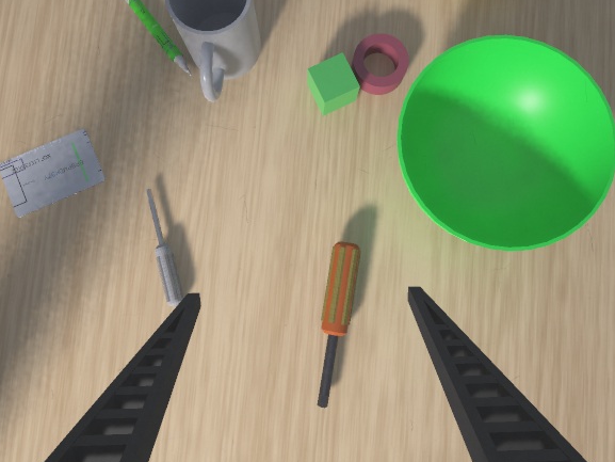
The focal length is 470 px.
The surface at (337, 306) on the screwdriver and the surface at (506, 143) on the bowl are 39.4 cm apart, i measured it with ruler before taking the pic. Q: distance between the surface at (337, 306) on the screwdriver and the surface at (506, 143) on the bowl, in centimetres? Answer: I'll go with the given 39.4 cm.
